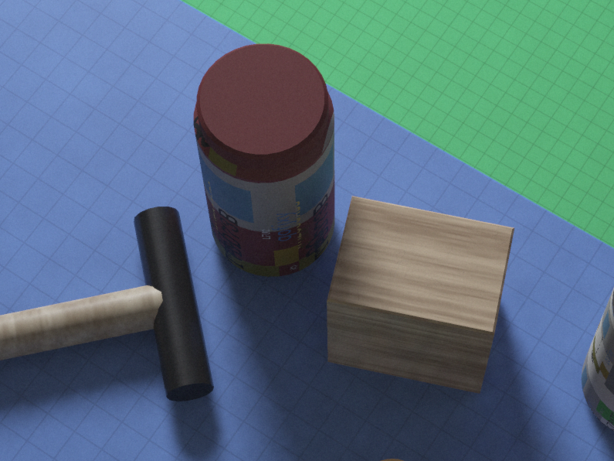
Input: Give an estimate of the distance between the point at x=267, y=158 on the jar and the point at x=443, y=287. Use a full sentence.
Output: As the crow flies, the point at x=267, y=158 on the jar to the point at x=443, y=287 is 4.5 in.
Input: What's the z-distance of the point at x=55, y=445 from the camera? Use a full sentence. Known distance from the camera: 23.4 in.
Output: The camera is separated from the point at x=55, y=445 by 23.4 in.
